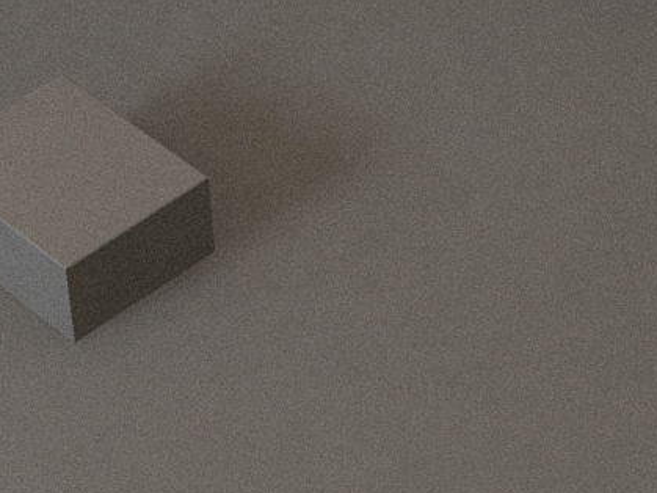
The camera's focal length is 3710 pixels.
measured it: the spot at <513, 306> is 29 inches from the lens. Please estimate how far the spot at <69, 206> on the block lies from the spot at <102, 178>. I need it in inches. 0.4
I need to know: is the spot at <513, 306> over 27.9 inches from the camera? Yep.
